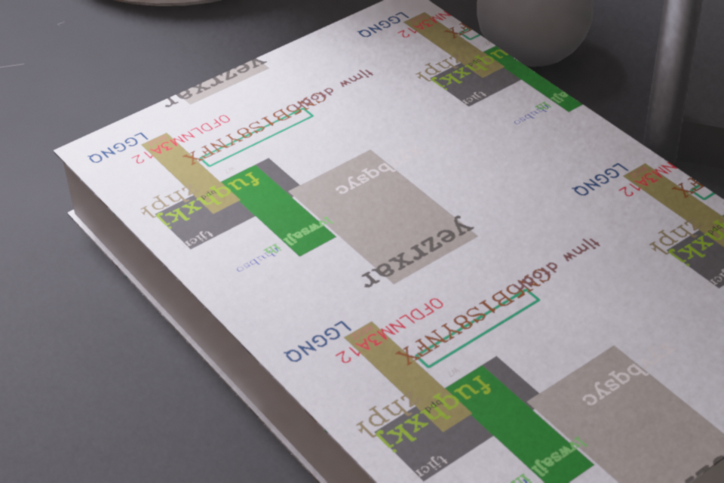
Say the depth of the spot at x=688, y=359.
around 38.1 cm
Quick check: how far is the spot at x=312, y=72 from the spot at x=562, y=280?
around 12.7 cm
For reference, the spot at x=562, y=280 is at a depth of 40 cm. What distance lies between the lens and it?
40 cm
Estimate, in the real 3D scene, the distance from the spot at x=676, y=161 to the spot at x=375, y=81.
around 10.7 cm
